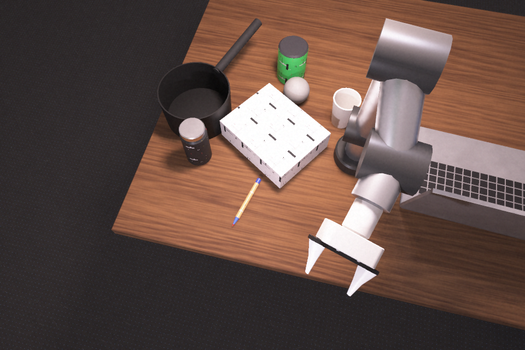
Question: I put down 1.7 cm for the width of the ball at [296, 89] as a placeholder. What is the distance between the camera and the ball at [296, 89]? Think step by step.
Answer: True span ≈ 6.5 cm
Edge pixels: (286, 81), (307, 97)
Apparent span = sqrt((307 - 286)^2 + (97 - 81)^2) = 26 px
Focal length ≈ 390 px
Depth = focal length * true span / apparent span = 390 * 6.5 / 26 = 97.5 cm
